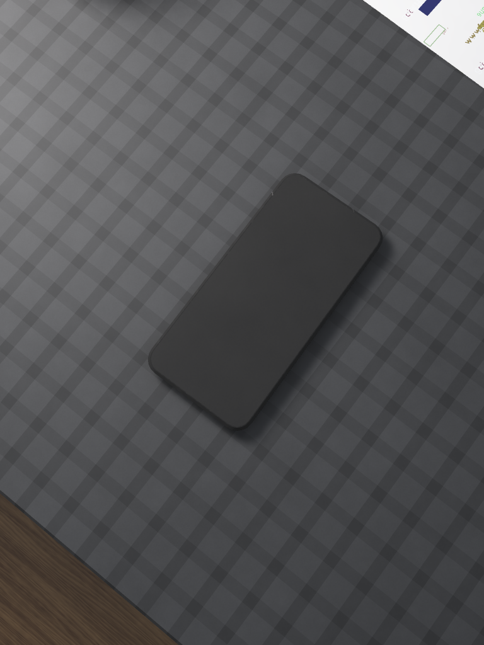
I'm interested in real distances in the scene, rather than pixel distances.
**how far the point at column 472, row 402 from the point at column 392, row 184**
136 mm

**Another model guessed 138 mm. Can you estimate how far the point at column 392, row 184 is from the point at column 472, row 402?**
136 mm

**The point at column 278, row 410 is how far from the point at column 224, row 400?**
32 mm

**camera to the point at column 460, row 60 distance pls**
411 mm

